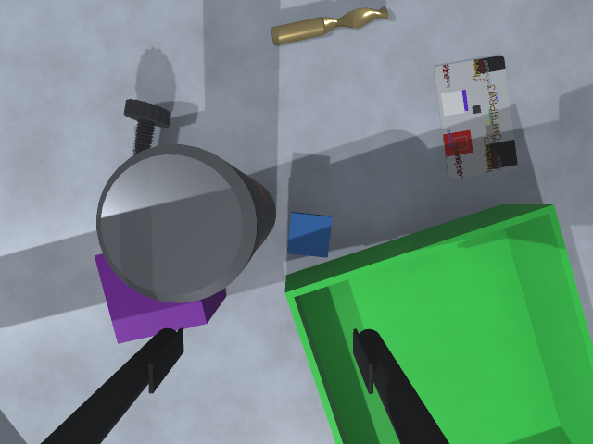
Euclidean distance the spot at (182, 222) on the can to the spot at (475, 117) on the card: 9.1 inches
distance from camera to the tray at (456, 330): 9.2 inches
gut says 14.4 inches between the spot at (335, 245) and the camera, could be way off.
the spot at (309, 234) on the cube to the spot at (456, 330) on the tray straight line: 5.6 inches
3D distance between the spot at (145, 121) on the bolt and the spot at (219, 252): 6.1 inches
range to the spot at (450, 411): 9.4 inches
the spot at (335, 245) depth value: 9.1 inches
